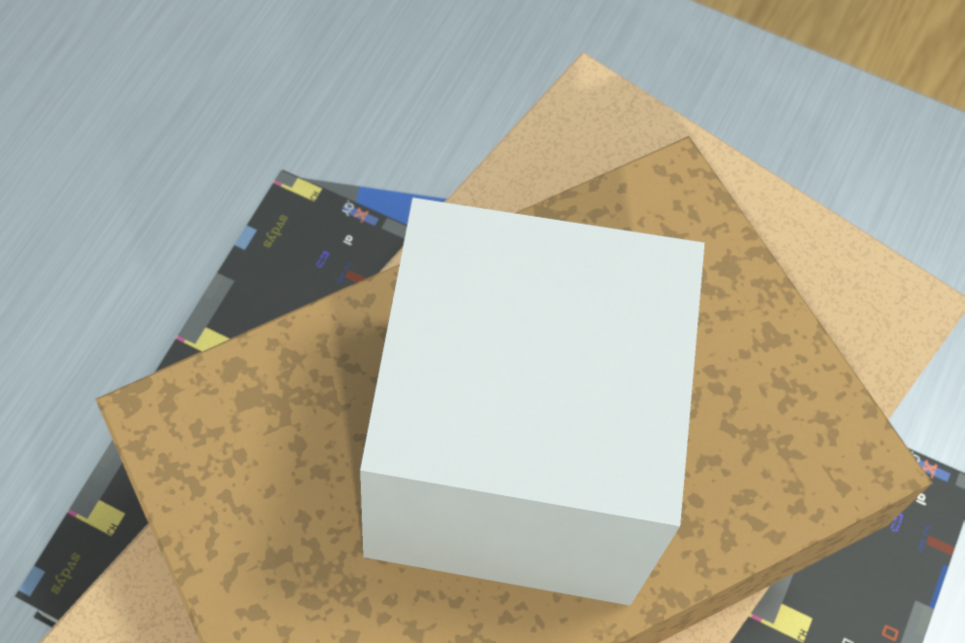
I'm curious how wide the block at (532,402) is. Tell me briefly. Edge to edge, the block at (532,402) spans 2.1 inches.
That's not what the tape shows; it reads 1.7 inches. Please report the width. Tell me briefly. Width-wise, the block at (532,402) comes in at 1.7 inches.
